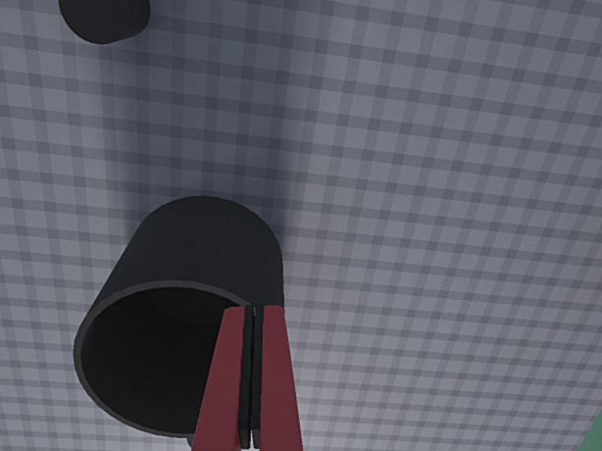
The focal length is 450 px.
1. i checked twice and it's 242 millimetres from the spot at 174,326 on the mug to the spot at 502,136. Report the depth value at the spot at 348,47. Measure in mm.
244
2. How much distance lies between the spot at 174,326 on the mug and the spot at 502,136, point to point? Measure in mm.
242
